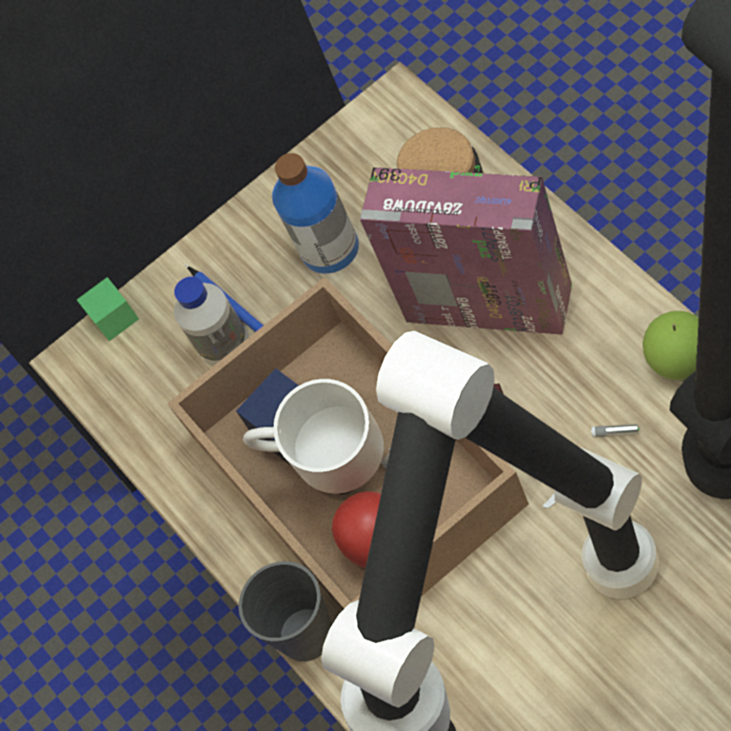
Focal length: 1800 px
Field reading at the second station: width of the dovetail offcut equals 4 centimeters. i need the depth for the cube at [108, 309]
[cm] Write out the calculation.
True size ≈ 5.3 cm
Edge pixels: (92, 288), (123, 330)
Size in pixels = √((123 - 92)² + (330 - 288)²) = 52 px
Distance = focal length × true size / size in pixels = 1800 × 5.3 / 52 = 183.5 cm
